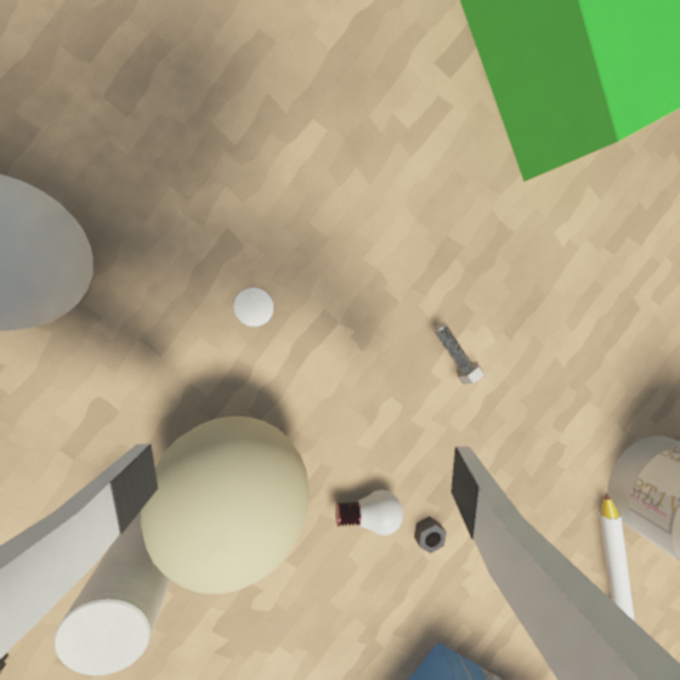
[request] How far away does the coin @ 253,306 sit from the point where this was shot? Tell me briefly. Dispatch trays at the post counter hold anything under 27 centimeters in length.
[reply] 16.5 centimeters or so.
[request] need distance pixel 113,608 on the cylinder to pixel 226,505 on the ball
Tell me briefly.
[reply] My estimate is 5.4 centimeters.
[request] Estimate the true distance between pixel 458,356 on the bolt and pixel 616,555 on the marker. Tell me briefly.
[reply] Just about 18.5 centimeters.
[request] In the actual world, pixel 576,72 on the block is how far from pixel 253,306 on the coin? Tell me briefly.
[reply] 16.6 centimeters
